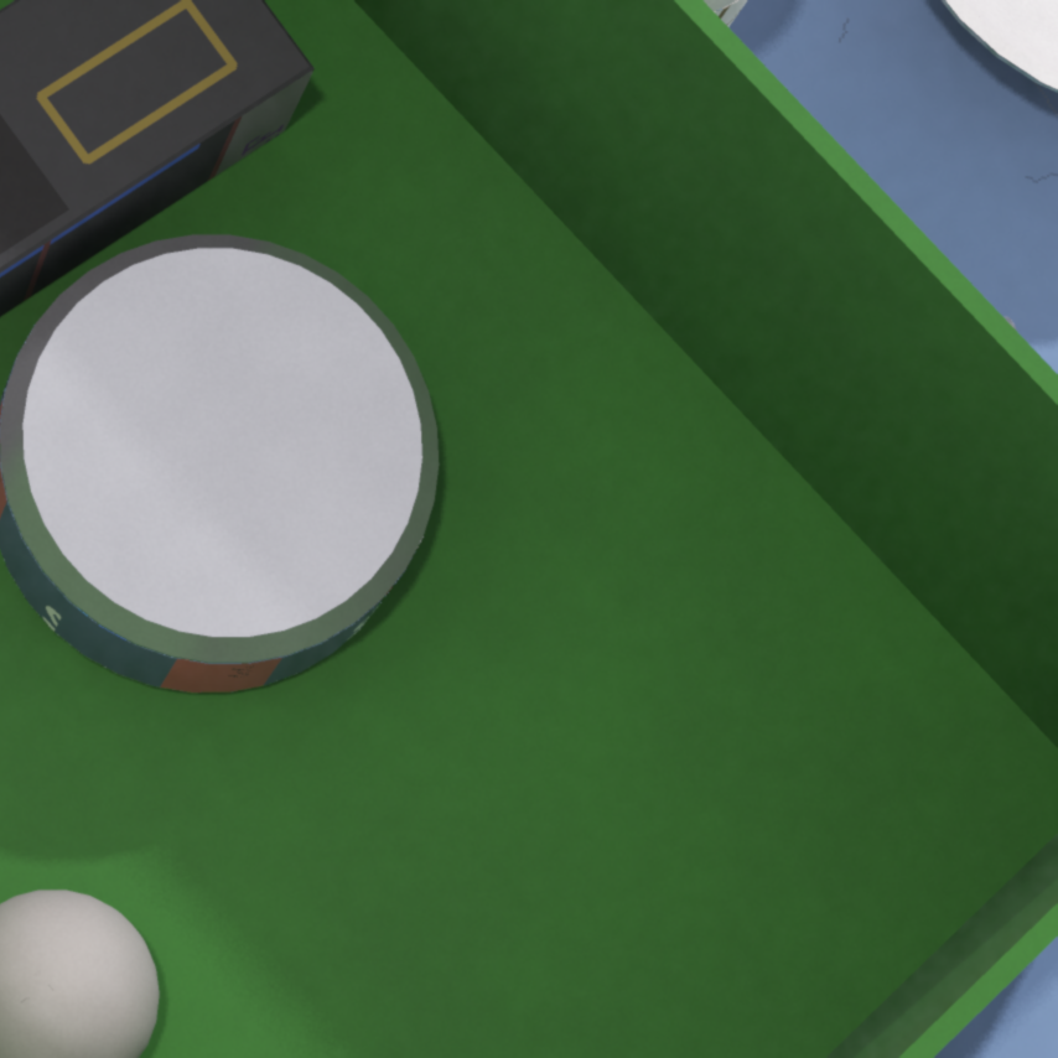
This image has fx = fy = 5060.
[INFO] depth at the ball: 93 centimetres.
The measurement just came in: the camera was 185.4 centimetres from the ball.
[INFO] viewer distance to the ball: 185.4 centimetres.
